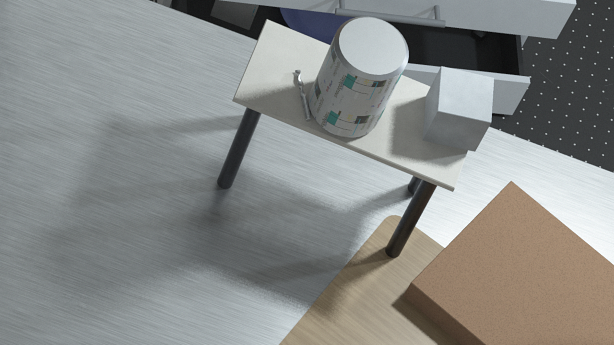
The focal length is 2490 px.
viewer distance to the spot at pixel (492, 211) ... 2.6 m
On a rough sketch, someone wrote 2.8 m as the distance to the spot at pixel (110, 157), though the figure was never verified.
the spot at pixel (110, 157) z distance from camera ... 2.56 m
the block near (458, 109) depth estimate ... 2.43 m
